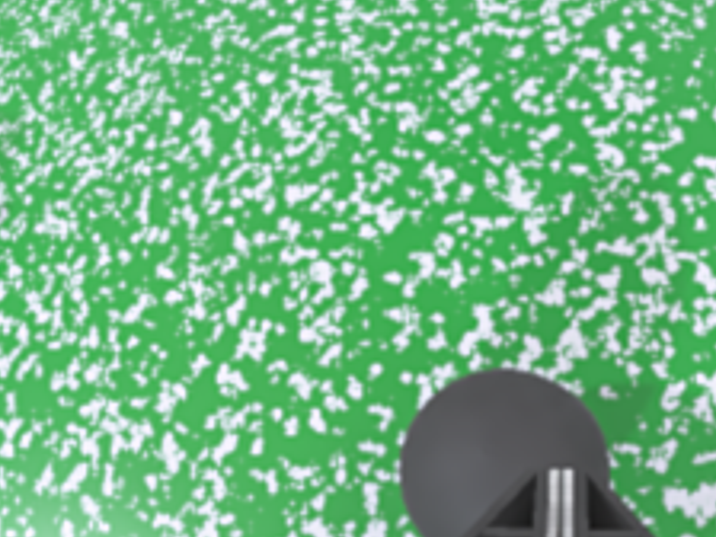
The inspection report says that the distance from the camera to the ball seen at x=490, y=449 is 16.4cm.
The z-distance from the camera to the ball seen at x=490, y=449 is 16.4cm.
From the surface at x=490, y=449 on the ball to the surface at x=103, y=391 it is 14.8cm.
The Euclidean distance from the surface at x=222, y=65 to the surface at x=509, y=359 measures 16.8cm.
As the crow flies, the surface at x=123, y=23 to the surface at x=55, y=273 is 12.2cm.
